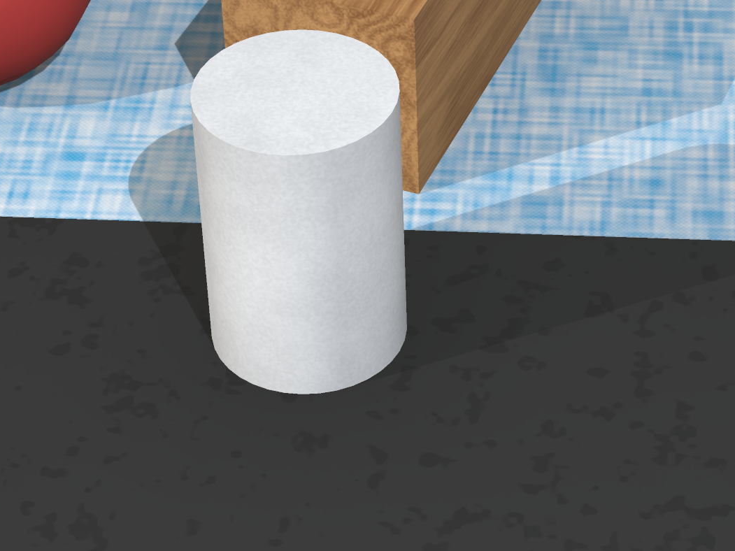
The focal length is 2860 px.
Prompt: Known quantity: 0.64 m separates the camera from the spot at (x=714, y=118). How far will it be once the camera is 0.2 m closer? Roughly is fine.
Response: 0.44 m

